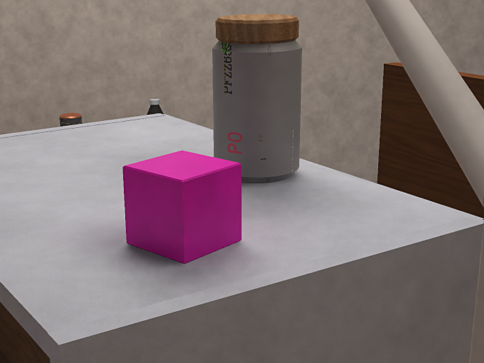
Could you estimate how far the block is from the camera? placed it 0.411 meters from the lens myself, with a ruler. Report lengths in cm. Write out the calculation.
Distance from the camera = 41.1 cm (from the question)
No estimate is needed, so the answer is 41.1 cm.
